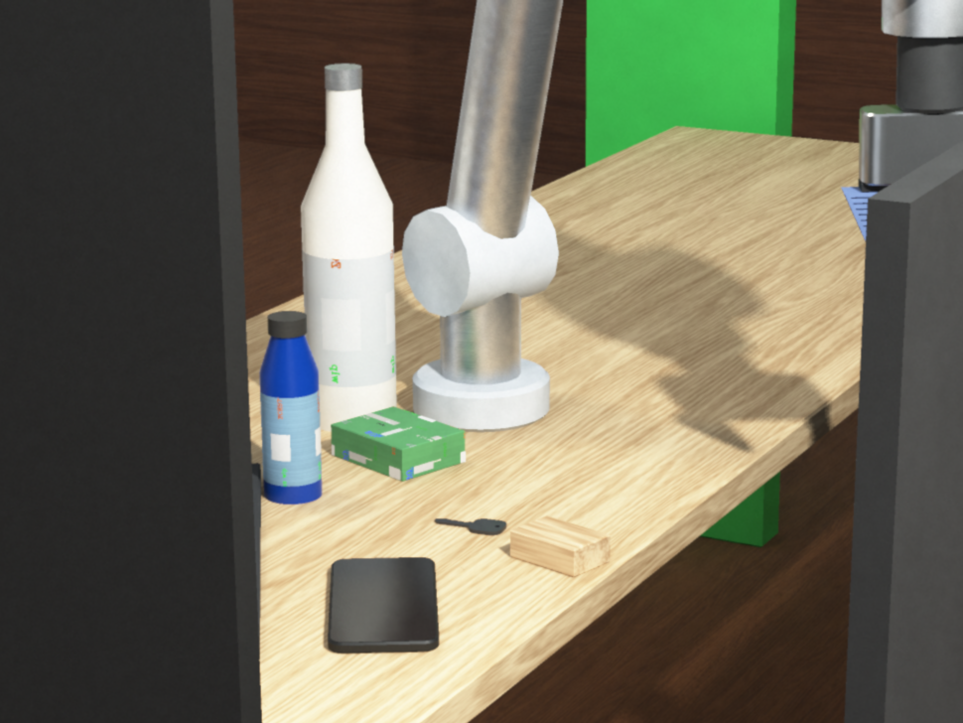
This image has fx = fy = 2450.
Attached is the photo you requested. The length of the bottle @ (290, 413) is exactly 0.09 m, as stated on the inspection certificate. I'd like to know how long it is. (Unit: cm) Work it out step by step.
True span ~ 9.0 cm (from the question)
No estimate is needed, so the answer is 9.0 cm.
